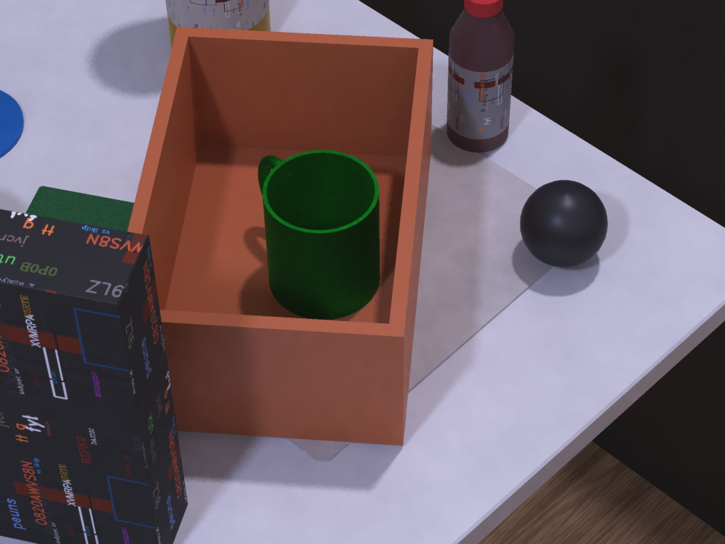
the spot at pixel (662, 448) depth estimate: 219.2 centimeters
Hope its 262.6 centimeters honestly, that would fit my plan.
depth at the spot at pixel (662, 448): 219.2 centimeters
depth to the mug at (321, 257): 133.3 centimeters
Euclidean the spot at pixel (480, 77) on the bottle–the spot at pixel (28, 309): 50.7 centimeters
